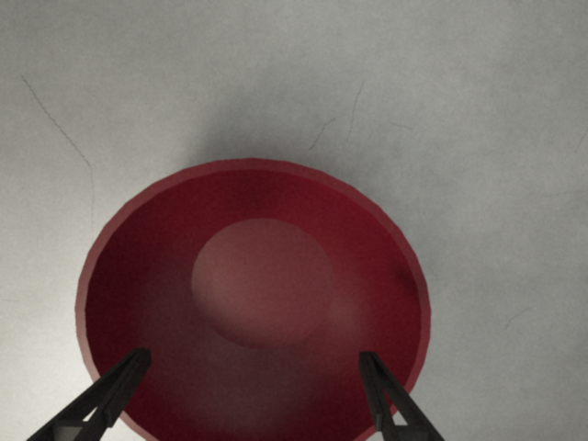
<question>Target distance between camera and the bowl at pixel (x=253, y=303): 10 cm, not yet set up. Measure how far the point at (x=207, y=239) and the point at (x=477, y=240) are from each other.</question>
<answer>About 11 cm apart.</answer>
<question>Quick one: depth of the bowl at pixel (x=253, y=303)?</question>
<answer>I'd estimate 14 cm.</answer>
